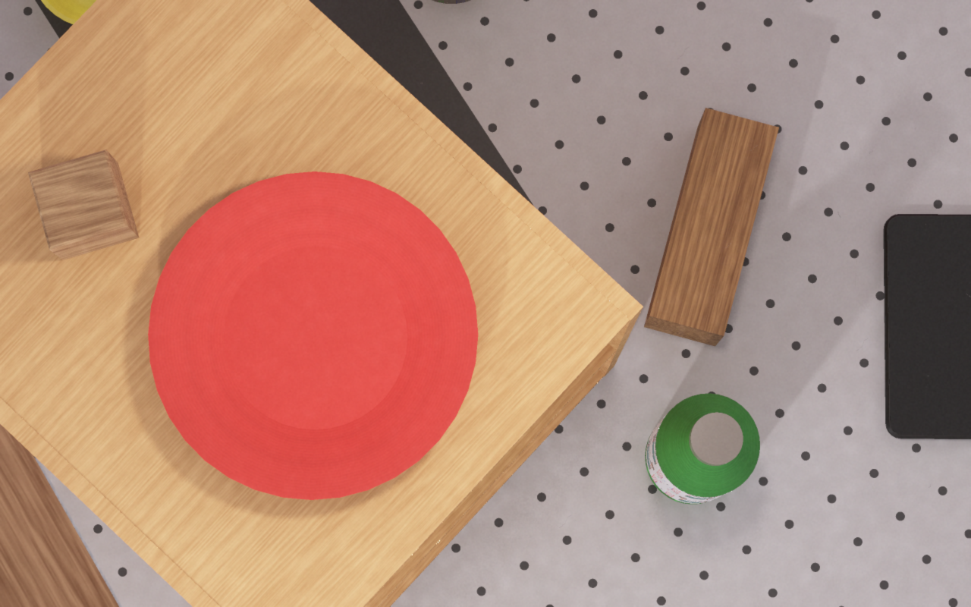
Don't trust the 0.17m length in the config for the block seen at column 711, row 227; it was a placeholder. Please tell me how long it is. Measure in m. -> About 0.14m
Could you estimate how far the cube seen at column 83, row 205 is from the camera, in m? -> About 1.23m
